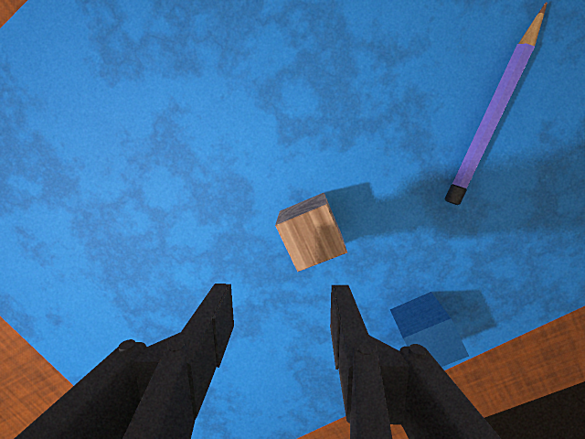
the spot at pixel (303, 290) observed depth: 9 inches
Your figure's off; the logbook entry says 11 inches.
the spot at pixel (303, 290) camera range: 11 inches
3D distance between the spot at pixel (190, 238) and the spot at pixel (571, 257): 12.8 inches
